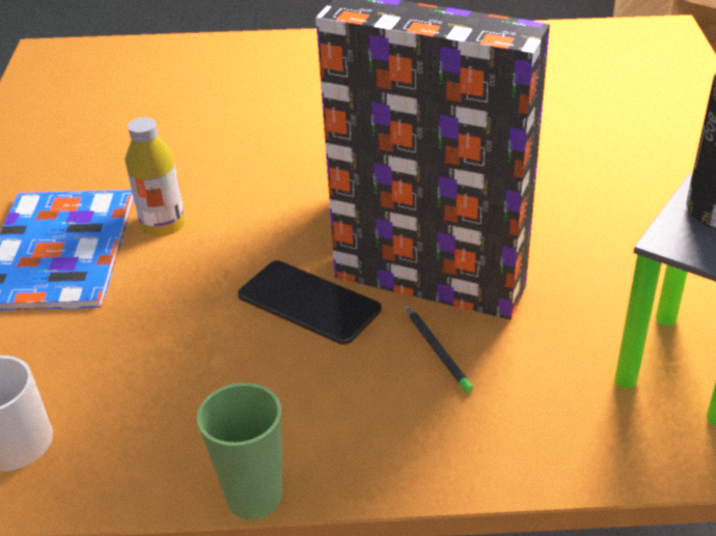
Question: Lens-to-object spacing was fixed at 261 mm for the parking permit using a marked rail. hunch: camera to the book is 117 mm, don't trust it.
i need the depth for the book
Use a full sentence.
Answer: Measured from the camera, the book is 1125 mm away.

